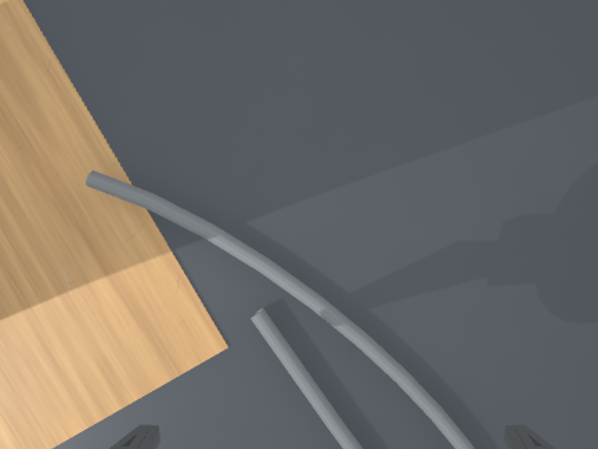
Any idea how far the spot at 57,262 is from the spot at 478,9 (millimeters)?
205
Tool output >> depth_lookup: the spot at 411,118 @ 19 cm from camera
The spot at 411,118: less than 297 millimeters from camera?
yes
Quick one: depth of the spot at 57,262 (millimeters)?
192
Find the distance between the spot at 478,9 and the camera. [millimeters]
188
